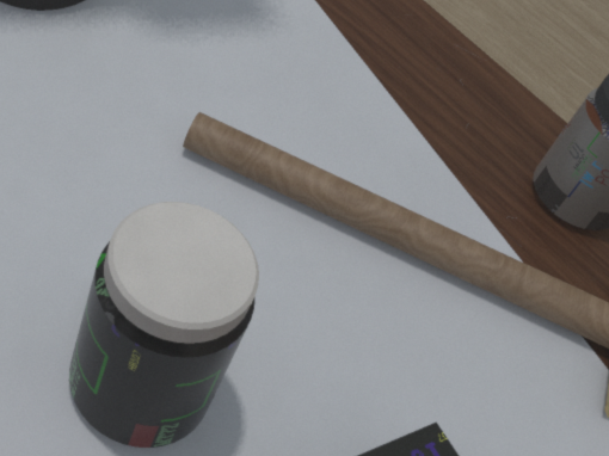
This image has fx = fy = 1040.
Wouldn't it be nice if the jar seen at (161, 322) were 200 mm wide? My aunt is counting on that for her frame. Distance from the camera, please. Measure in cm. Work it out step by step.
Actual size ≈ 7.1 cm
Edges: (89, 290), (231, 358)
Size in pixels = √((231 - 89)² + (358 - 290)²) = 157 px
Distance from the camera = focal length × actual size / size in pixels = 1040 × 7.1 / 157 = 47.0 cm
